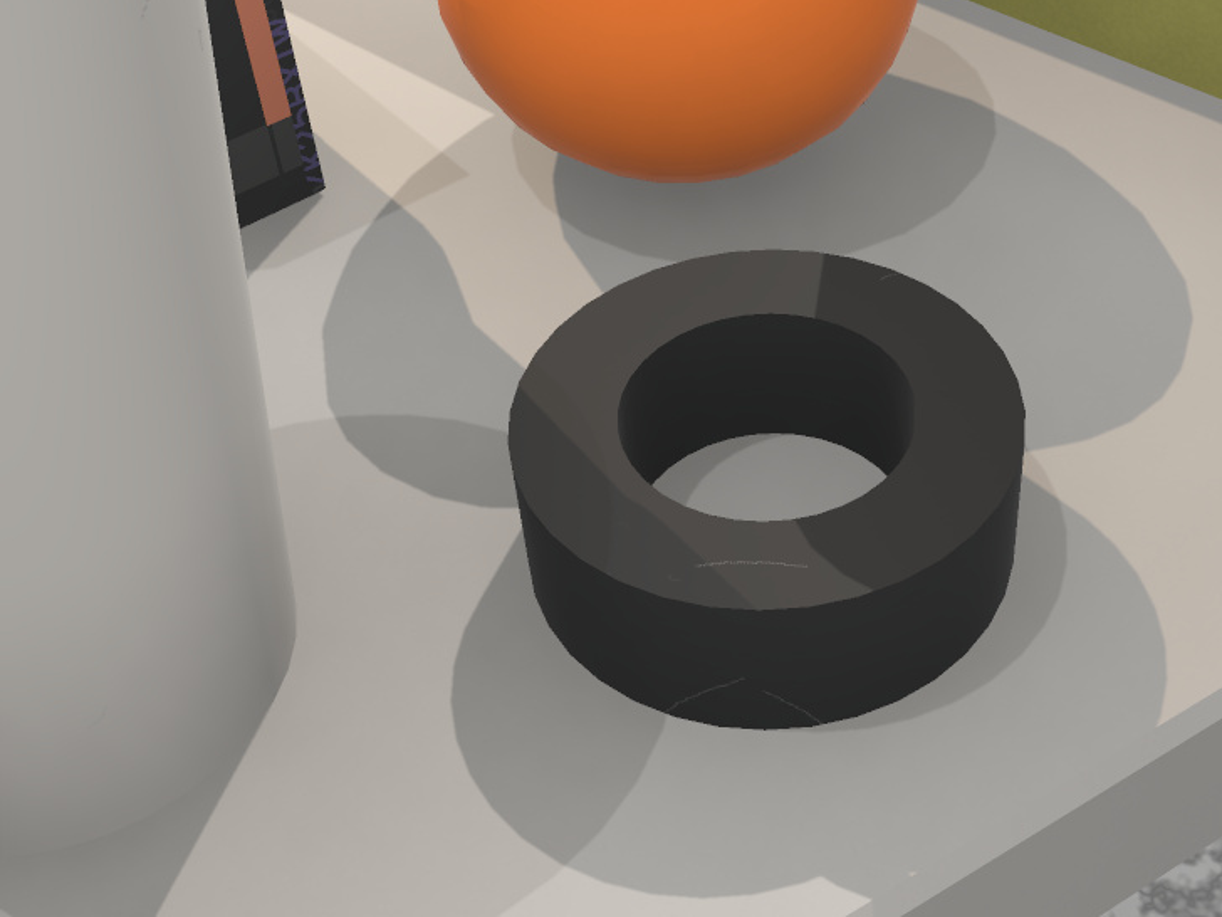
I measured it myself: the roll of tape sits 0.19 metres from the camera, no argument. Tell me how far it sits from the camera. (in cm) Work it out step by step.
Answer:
Distance from the camera = 19.0 cm, as given
No estimate is needed, so the answer is 19.0 cm.
